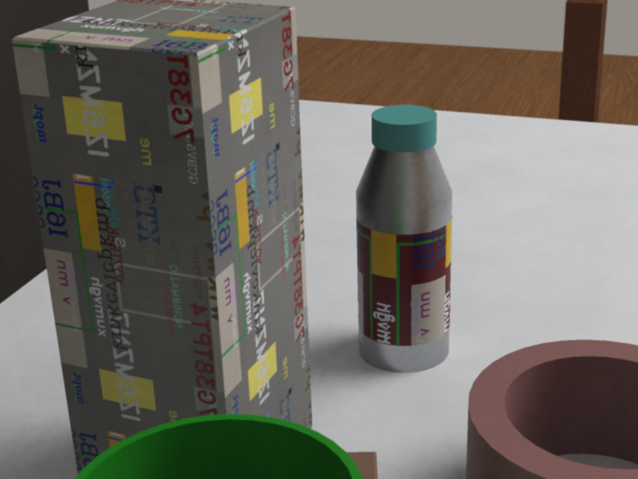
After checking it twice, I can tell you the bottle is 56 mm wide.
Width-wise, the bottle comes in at 56 mm.
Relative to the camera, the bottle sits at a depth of 613 mm.
